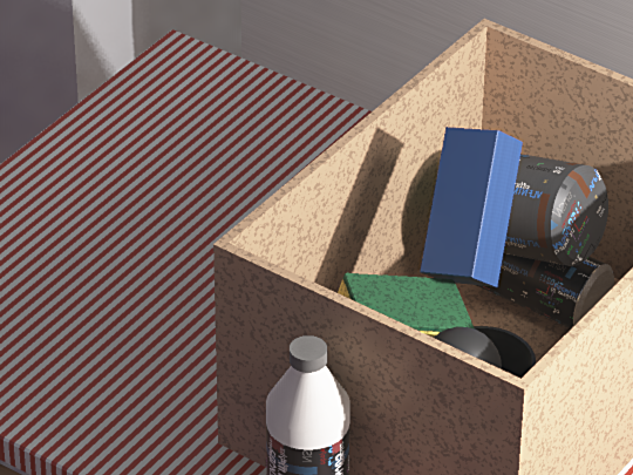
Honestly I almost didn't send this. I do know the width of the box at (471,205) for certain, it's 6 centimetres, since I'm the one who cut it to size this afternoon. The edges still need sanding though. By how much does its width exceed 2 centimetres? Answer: Going by the figure you gave, it's 4 centimetres.
